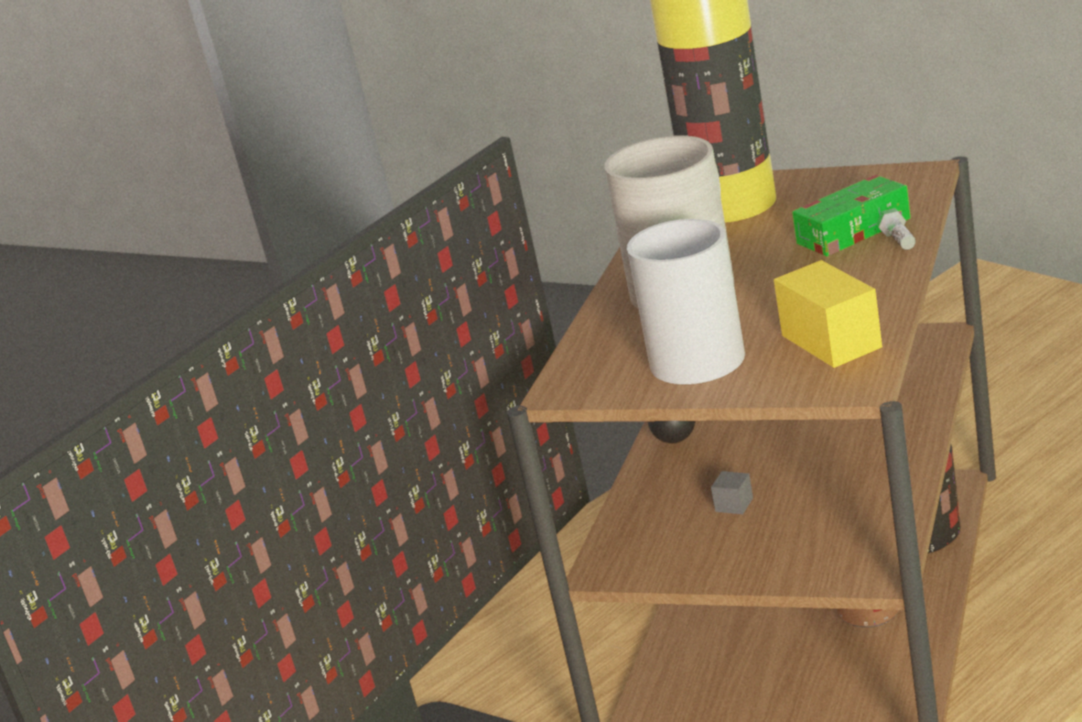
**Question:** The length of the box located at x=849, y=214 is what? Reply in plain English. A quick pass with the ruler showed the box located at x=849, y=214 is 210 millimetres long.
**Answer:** The longest visible dimension of the box located at x=849, y=214 is 210 millimetres.

